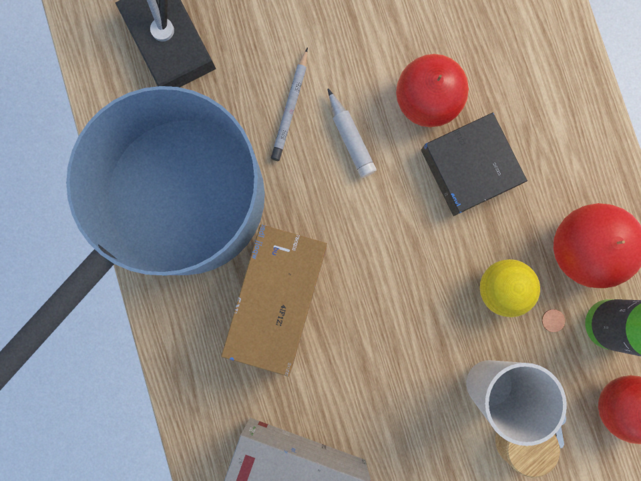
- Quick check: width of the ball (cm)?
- 5.5 cm or so.
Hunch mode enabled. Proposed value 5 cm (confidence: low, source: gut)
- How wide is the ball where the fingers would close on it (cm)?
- Looks like 5.5 cm.
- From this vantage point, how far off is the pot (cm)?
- The camera is 62.4 cm from the pot.
